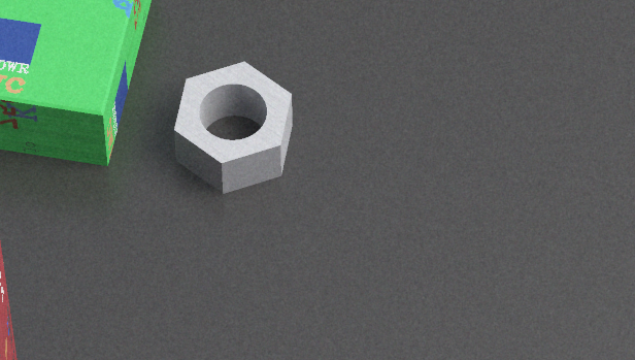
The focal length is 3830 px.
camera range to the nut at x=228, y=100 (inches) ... 45.3
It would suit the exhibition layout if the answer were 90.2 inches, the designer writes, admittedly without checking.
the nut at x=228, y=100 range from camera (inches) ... 45.3
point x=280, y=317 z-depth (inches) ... 44.1
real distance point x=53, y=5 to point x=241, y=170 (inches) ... 3
